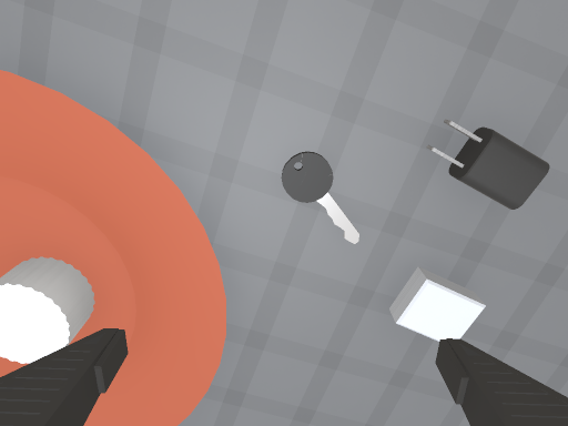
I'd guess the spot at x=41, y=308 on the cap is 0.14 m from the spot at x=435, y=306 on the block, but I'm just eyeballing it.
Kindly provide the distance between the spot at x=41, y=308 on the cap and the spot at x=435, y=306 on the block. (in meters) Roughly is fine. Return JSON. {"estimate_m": 0.18}
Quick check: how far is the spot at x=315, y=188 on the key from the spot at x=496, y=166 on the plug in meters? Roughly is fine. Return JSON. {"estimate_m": 0.08}
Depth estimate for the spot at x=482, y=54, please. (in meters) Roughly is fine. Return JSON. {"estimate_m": 0.16}
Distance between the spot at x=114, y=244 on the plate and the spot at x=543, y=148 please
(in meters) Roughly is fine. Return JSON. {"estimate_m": 0.21}
